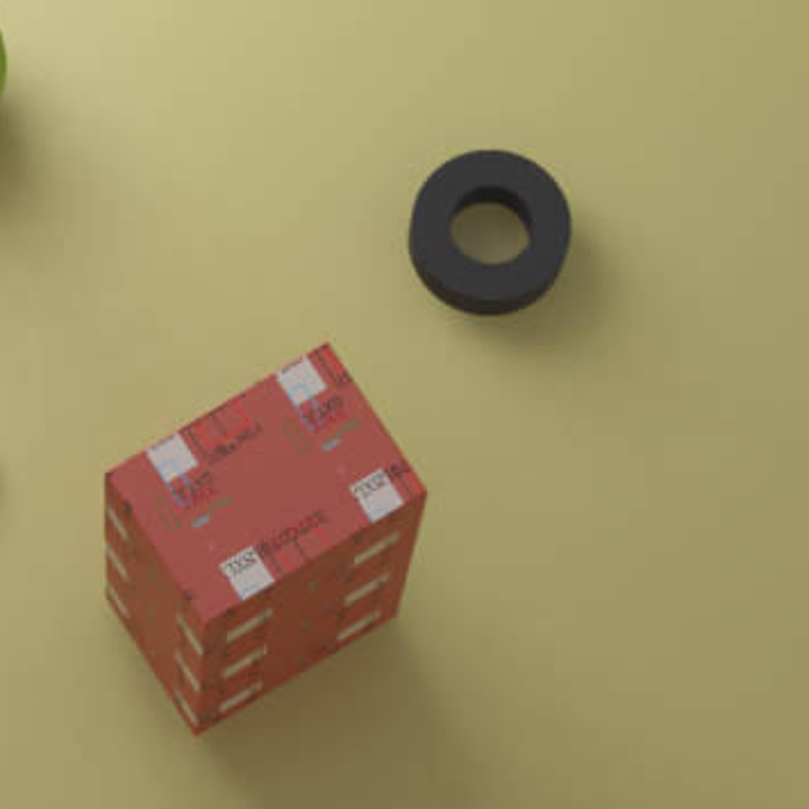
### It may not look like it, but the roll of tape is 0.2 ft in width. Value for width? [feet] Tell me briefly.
0.2 ft

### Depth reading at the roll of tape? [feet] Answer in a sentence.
The camera is 5 ft from the roll of tape.

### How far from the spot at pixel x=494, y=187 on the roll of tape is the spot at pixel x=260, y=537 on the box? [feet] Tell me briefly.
0.8 ft

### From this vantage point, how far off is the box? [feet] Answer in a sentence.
The depth is 4.4 ft.

